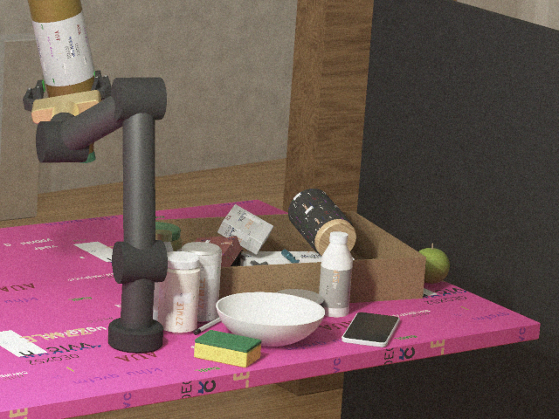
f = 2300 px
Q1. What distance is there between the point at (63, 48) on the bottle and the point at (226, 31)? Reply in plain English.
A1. Measured point to point, the point at (63, 48) on the bottle and the point at (226, 31) are 3.77 m apart.

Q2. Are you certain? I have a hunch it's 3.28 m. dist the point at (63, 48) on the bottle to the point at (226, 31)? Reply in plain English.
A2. A string stretched from the point at (63, 48) on the bottle to the point at (226, 31) would measure 3.77 m.

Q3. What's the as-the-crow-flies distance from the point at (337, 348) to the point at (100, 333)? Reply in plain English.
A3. Going straight from the point at (337, 348) to the point at (100, 333) covers 0.38 m.

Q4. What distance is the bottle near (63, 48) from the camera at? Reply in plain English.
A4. Along the camera's viewing axis, the bottle near (63, 48) is 3.9 m out.

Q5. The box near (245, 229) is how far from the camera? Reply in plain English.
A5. The depth of the box near (245, 229) is 3.98 m.

